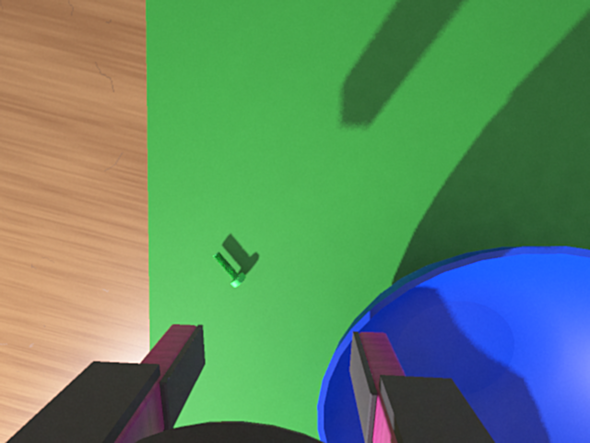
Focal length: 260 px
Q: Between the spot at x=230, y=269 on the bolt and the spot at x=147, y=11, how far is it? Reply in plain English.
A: The spot at x=230, y=269 on the bolt and the spot at x=147, y=11 are 143 millimetres apart.
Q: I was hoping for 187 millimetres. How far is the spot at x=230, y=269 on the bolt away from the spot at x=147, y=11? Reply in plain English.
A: A straight line from the spot at x=230, y=269 on the bolt to the spot at x=147, y=11 would be 143 millimetres long.
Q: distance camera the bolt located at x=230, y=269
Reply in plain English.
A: The bolt located at x=230, y=269 is at a depth of 158 millimetres.
